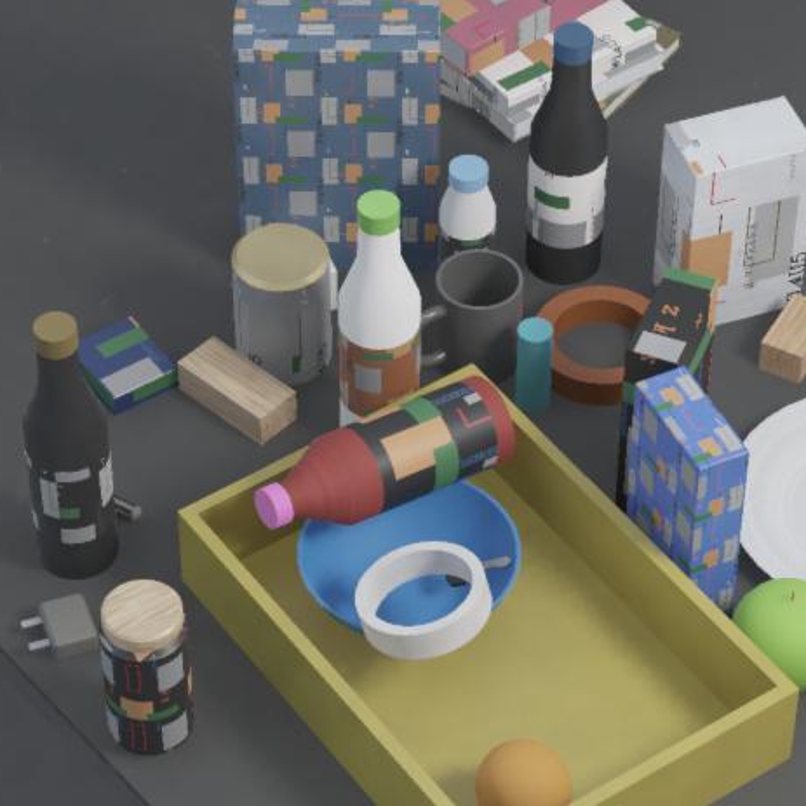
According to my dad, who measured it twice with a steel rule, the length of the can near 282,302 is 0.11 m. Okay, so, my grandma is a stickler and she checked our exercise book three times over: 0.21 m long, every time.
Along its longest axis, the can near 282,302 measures 0.11 m.
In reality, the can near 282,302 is 0.07 m wide.
